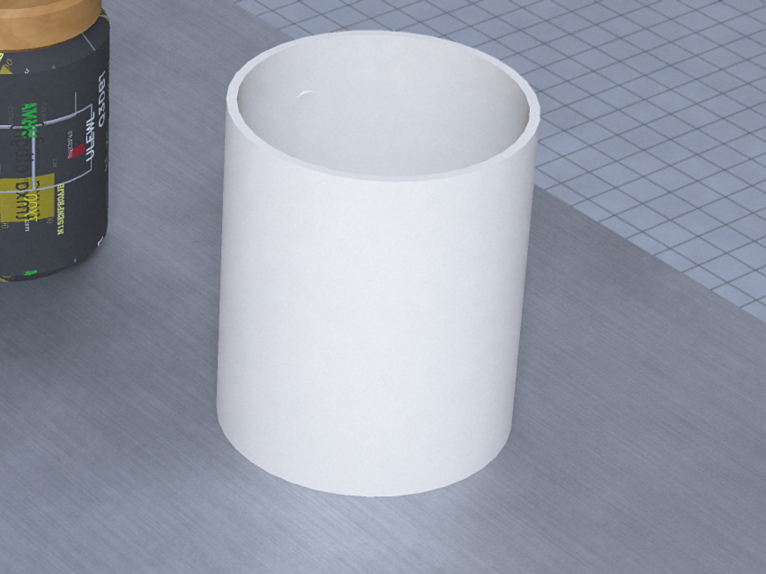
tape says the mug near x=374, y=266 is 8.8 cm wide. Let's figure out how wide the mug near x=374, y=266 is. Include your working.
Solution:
Actual size = 8.8 cm, as given
So the width is 8.8 cm.
